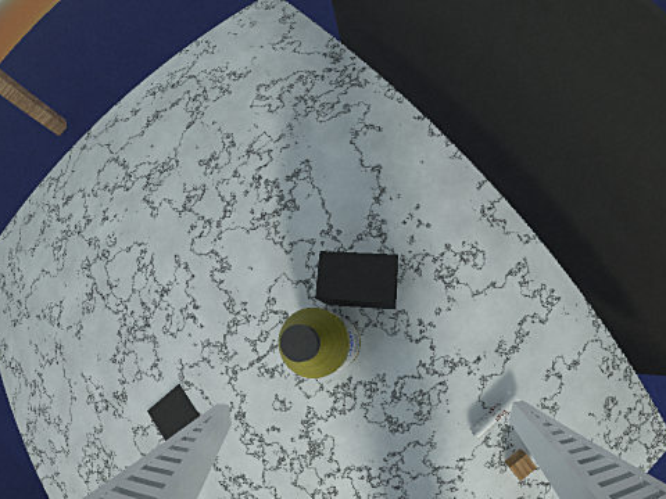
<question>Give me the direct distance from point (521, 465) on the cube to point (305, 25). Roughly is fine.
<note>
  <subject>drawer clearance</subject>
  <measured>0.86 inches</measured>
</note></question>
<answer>29 inches</answer>
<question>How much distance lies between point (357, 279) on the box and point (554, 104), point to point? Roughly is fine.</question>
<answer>14 inches</answer>
